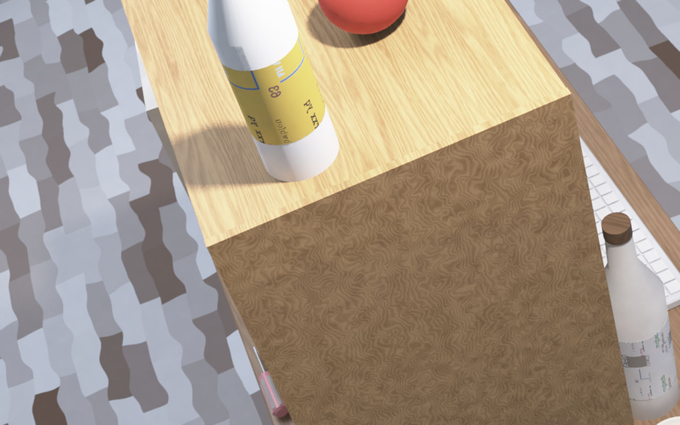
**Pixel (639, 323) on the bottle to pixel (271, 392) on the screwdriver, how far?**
Approx. 49.6 cm.

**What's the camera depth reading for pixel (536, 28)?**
Approx. 353.8 cm.

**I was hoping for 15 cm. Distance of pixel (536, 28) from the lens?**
Approx. 353.8 cm.

